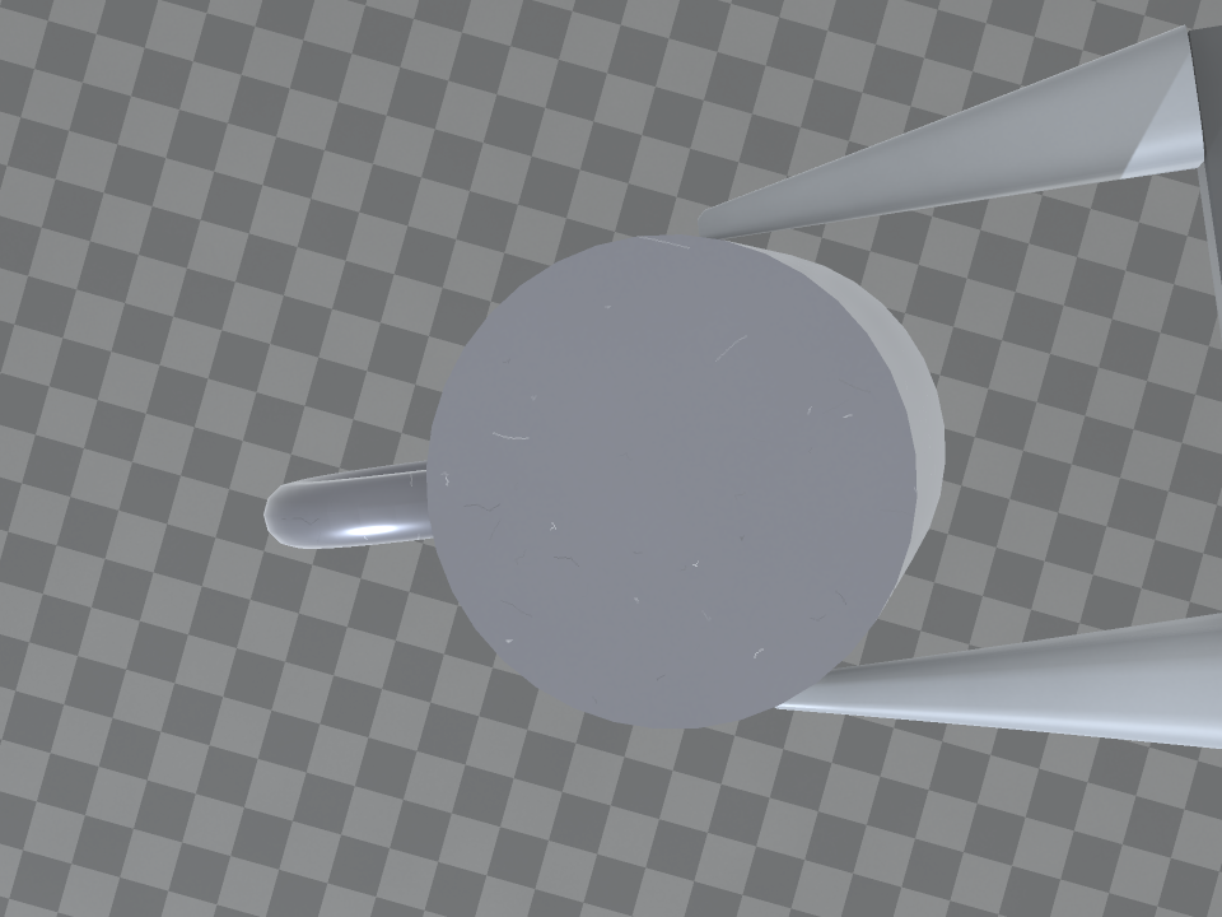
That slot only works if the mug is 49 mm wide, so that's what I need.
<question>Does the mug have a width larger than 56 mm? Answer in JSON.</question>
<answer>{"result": true}</answer>
